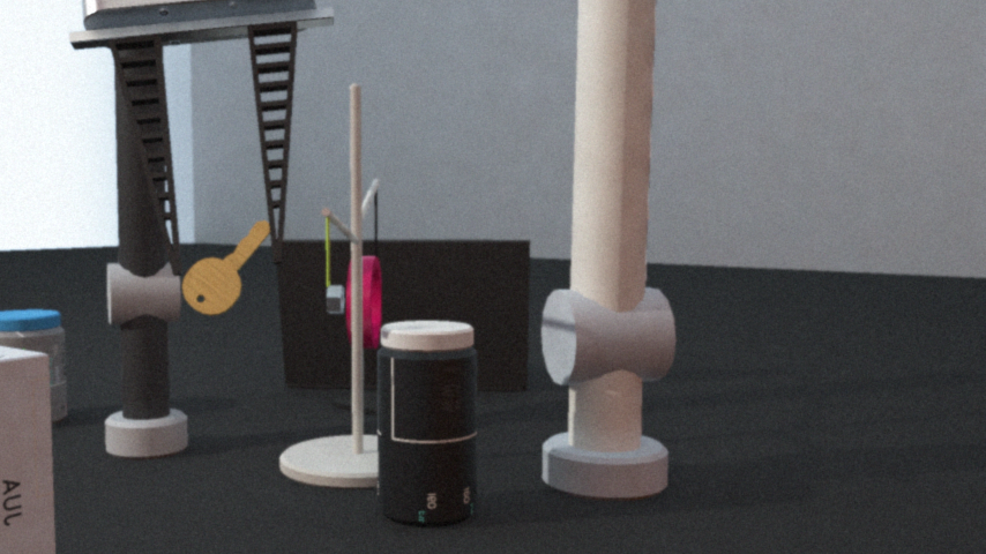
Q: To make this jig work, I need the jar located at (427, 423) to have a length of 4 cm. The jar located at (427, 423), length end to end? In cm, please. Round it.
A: About 15 cm.
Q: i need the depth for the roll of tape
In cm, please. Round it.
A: About 106 cm.
